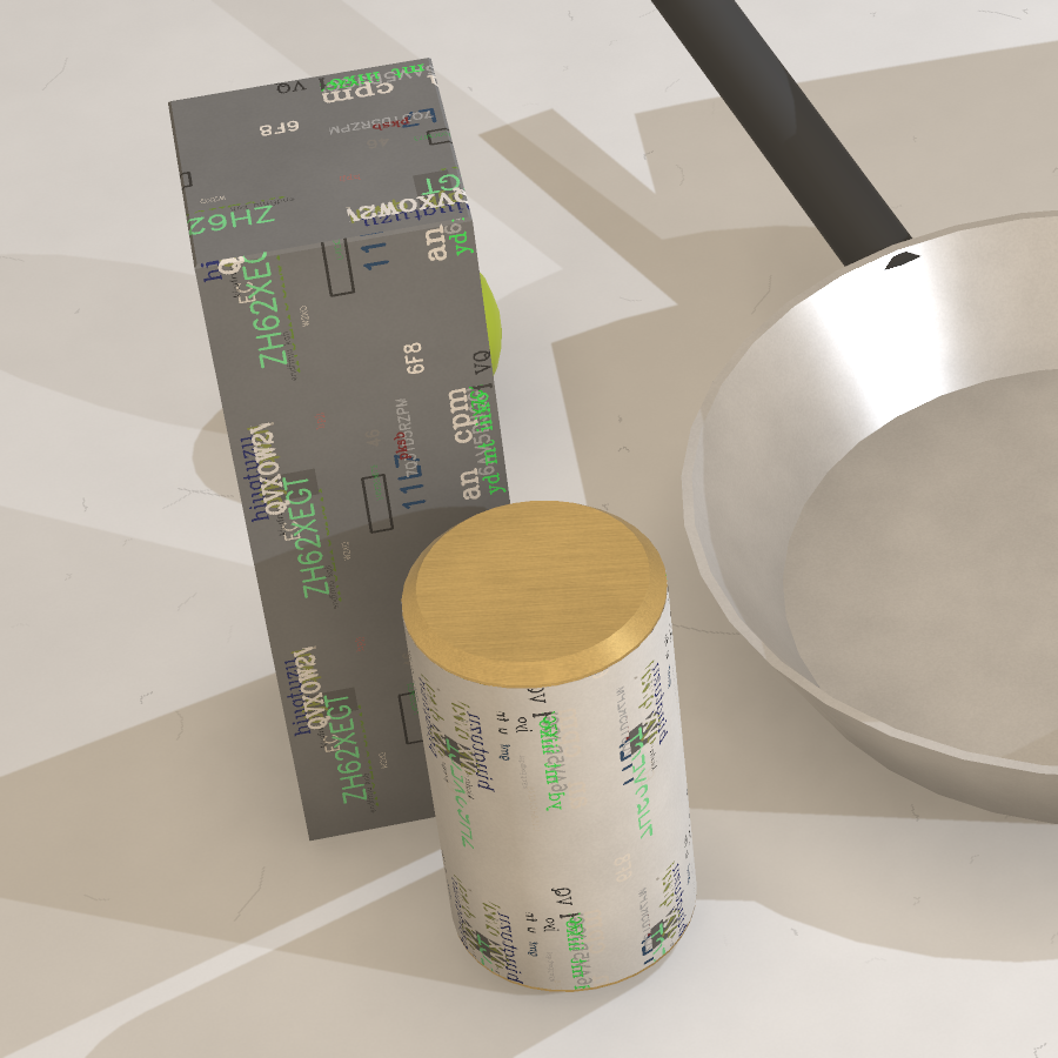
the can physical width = 2.5 inches.
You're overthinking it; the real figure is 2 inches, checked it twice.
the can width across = 2 inches.
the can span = 4.1 inches.
